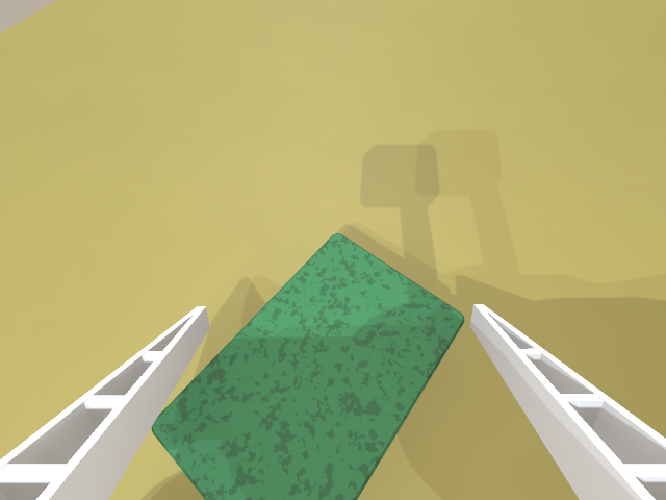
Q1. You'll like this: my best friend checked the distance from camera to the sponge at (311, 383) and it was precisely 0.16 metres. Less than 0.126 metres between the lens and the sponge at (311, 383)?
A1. nope

